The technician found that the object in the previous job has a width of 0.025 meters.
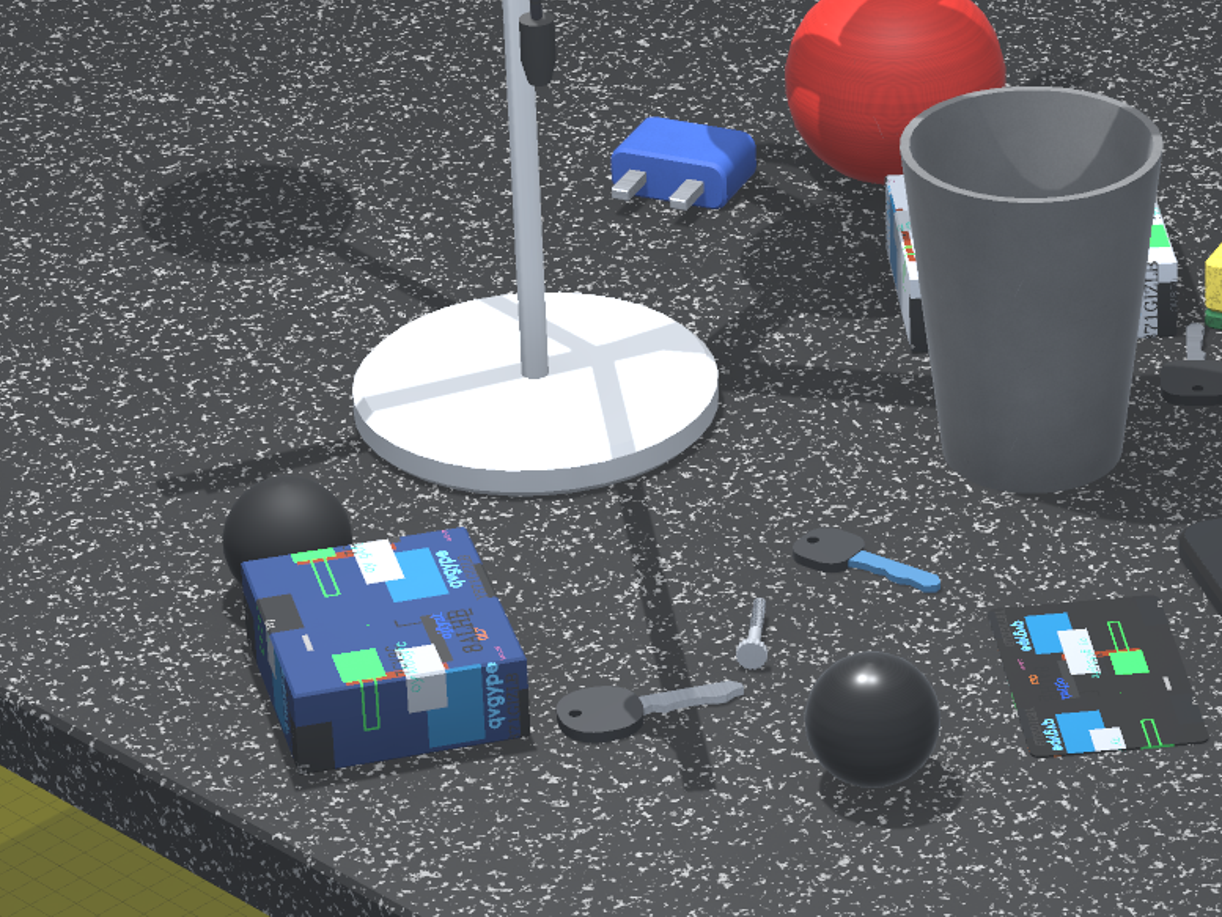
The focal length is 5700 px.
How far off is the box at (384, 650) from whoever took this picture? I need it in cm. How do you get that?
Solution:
Actual size ≈ 7.6 cm
Opposite edges: (260, 670), (512, 628)
Apparent size = √((512 − 260)² + (670 − 628)²) = 255 px
Distance = focal length × actual size / apparent size = 5700 × 7.6 / 255 = 169.9 cm
